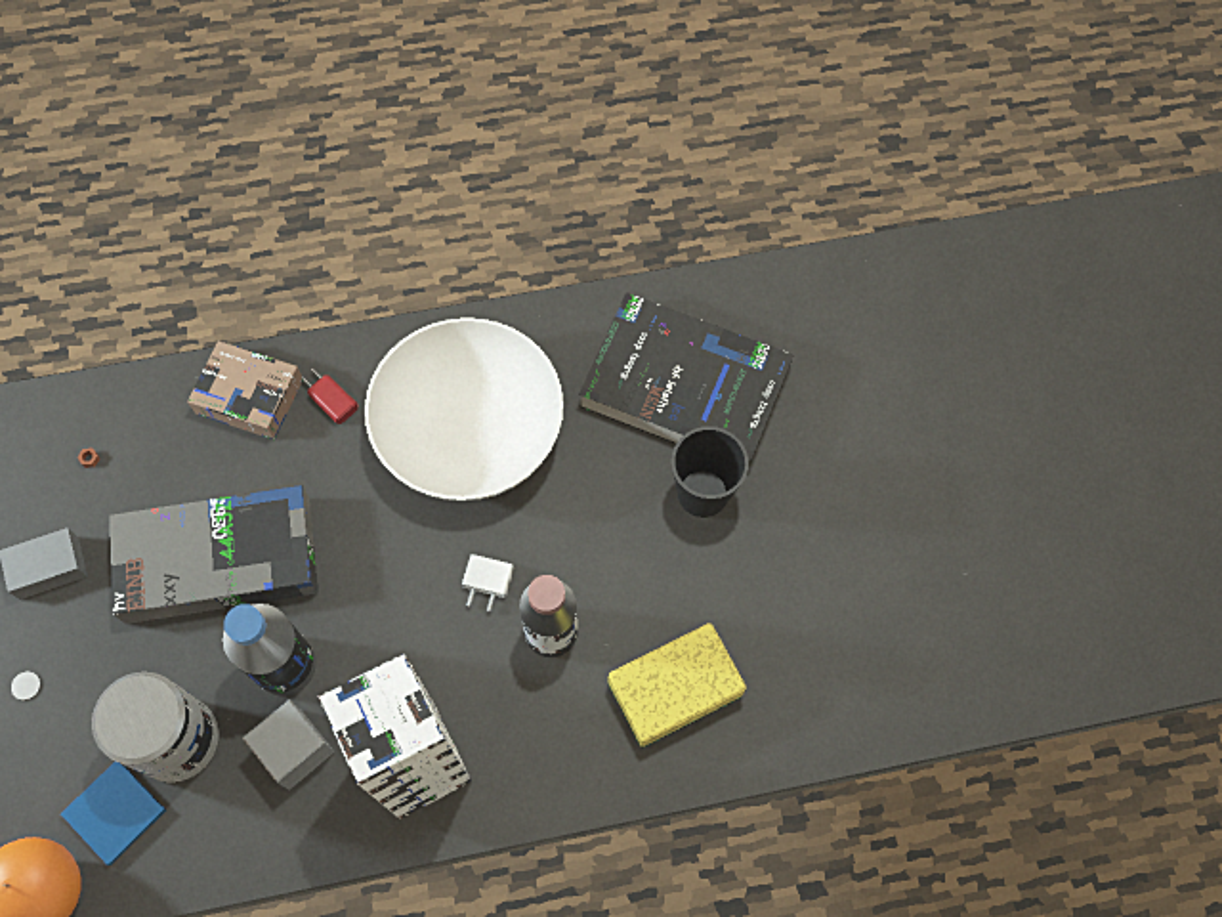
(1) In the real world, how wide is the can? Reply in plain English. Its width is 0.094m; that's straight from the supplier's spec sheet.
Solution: Measured across, the can comes to 0.094m.
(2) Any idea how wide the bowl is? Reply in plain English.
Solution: The physical width of the bowl comes out to 0.242m.
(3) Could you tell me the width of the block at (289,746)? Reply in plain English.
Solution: In reality, the block at (289,746) is 0.067m wide.
